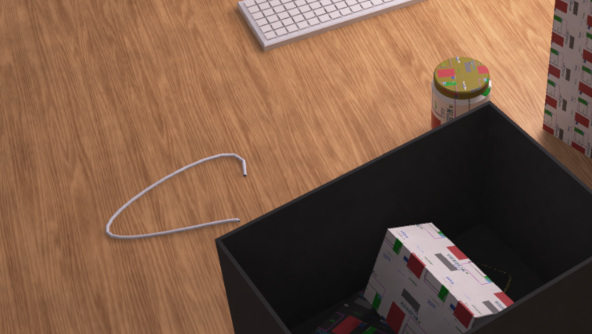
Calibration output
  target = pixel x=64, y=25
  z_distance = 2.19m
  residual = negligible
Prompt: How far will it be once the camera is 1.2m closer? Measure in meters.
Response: 0.99

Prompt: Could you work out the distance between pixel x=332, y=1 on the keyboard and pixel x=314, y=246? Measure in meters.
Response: 0.75

